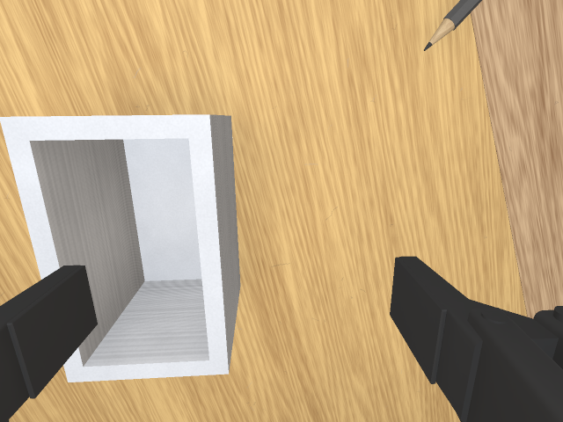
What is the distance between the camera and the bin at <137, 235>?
17.5 cm
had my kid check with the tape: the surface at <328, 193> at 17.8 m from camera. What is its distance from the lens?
17.8 m can't be right. It looks like about 17.8 cm.
